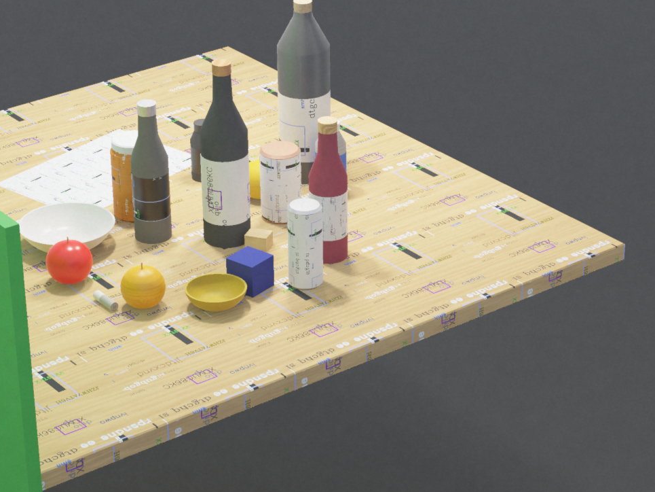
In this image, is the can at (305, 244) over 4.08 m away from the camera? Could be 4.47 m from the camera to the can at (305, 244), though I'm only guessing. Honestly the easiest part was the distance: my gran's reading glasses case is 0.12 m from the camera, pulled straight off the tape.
nope
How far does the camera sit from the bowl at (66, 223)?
about 3.33 m
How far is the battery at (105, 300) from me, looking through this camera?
about 3.09 m
